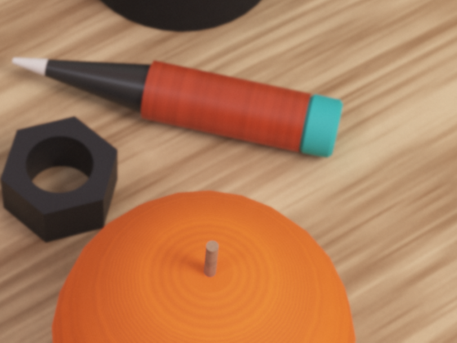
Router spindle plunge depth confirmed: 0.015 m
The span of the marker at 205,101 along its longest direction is 0.09 m.
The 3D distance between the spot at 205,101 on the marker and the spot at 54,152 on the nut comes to 0.04 m.
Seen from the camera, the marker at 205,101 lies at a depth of 0.41 m.
